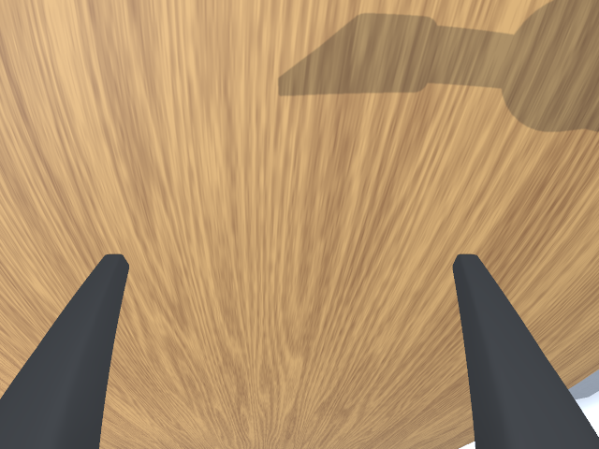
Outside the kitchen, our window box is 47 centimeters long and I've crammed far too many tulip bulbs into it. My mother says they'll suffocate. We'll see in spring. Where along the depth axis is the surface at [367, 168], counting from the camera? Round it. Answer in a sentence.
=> The z-distance from the camera to the surface at [367, 168] is 17 centimeters.
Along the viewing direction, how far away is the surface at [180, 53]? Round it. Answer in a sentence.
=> Along the camera's viewing axis, the surface at [180, 53] is 13 centimeters out.
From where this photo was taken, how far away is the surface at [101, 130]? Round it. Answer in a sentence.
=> Along the camera's viewing axis, the surface at [101, 130] is 15 centimeters out.
